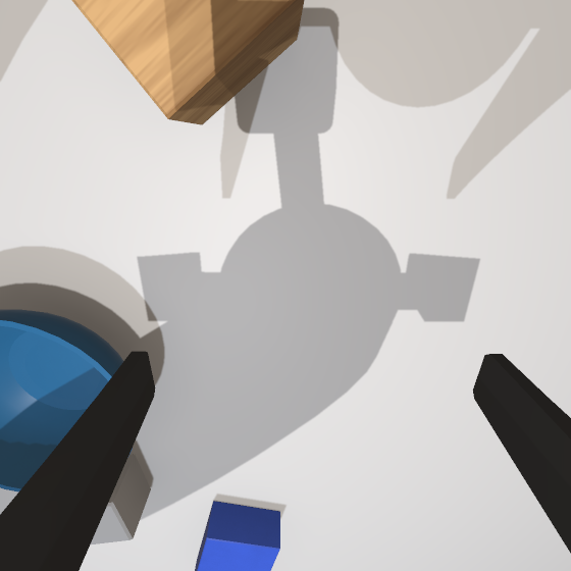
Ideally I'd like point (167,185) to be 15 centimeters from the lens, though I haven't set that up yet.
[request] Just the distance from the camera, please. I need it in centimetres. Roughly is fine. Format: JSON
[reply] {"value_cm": 16}
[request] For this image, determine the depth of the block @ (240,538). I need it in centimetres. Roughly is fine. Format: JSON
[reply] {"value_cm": 24}
